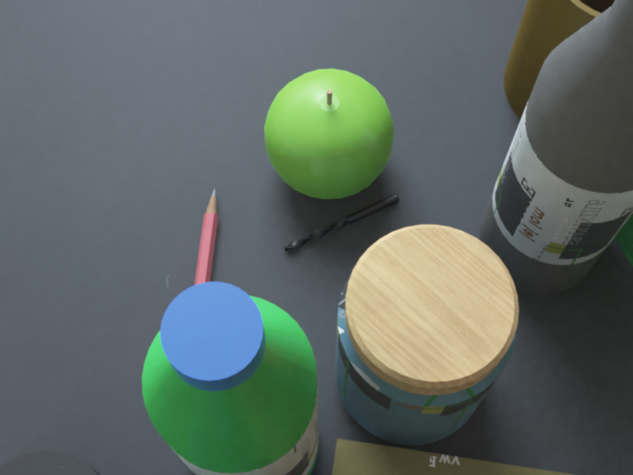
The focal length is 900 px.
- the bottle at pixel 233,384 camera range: 26.7 centimeters.
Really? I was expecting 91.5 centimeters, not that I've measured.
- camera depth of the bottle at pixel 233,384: 26.7 centimeters.
